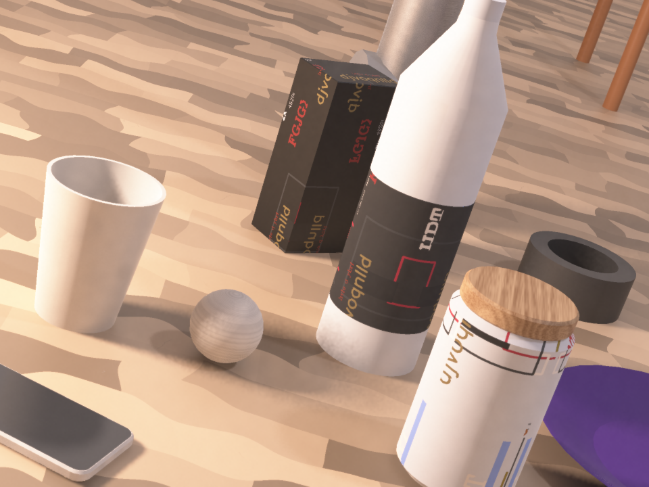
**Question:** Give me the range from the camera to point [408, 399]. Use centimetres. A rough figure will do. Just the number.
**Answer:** 101

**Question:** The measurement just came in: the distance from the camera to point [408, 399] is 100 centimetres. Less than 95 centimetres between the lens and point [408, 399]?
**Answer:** no

